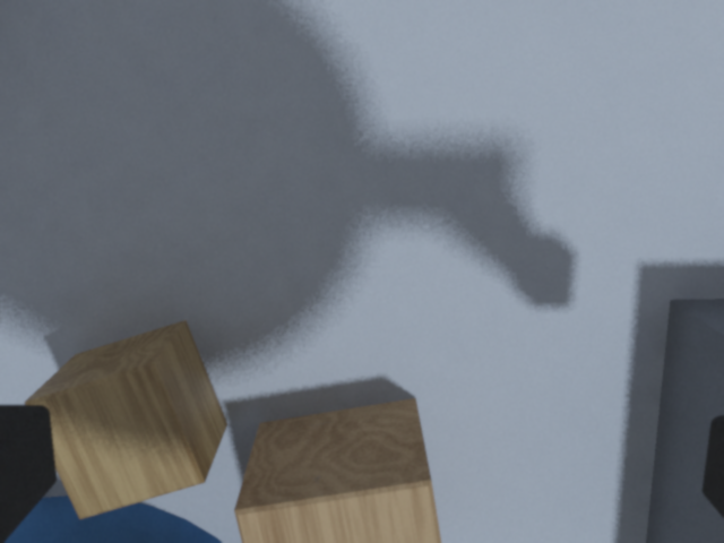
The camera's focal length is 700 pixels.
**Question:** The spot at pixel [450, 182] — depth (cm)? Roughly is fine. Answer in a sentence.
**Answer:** I'd estimate 15 centimetres.

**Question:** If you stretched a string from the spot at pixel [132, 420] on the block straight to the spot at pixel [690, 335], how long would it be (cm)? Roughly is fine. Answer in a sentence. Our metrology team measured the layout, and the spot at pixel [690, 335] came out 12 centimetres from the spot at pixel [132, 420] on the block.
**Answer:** The stated value is 12 centimetres.

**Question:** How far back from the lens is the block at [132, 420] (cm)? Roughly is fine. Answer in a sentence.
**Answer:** That's 14 centimetres.

